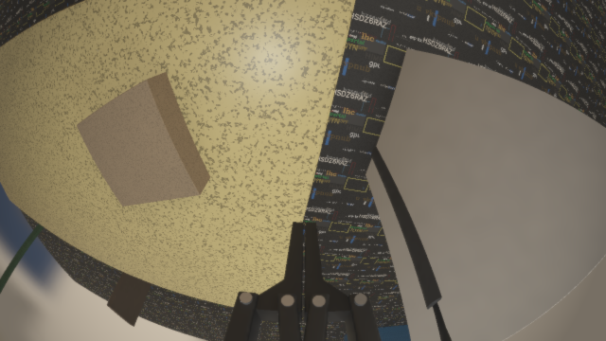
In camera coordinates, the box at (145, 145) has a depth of 0.17 m.
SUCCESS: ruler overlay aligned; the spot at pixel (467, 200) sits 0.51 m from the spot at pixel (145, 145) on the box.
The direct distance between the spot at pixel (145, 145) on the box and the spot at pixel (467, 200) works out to 0.51 m.
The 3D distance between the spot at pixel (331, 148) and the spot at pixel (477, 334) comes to 0.81 m.
